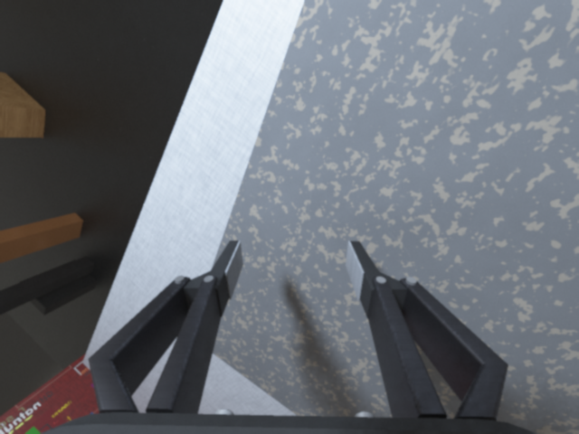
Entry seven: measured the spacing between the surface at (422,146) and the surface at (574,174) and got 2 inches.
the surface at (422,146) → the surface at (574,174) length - 2 inches
